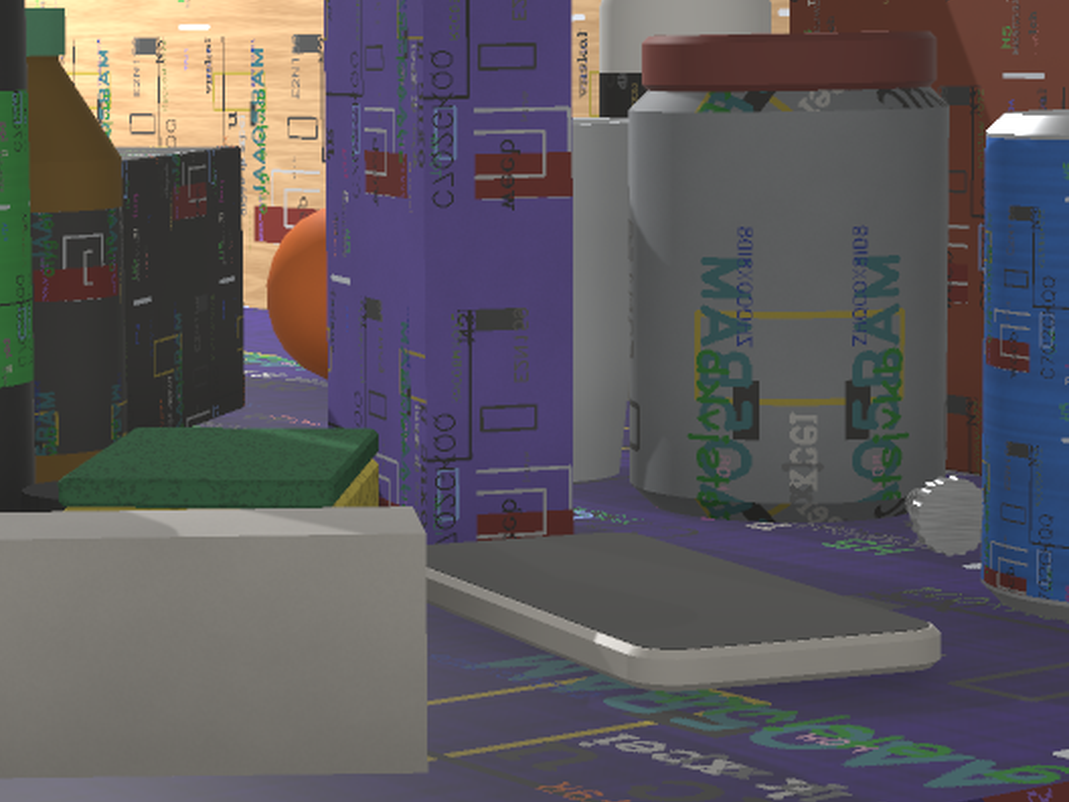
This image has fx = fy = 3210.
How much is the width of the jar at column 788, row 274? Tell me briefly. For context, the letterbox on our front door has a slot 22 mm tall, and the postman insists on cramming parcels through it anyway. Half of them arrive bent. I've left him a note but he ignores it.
The width of the jar at column 788, row 274 is 83 mm.

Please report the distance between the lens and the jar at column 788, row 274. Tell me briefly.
The distance between the lens and the jar at column 788, row 274 is 836 mm.

